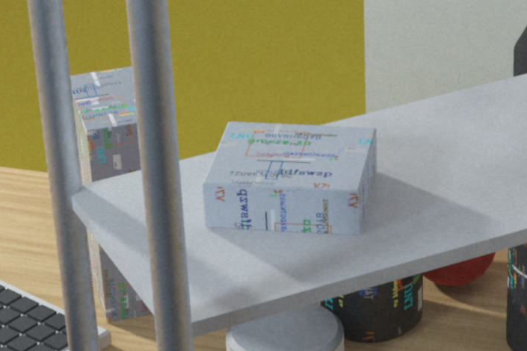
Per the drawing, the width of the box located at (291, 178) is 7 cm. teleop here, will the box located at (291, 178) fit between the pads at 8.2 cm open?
yes
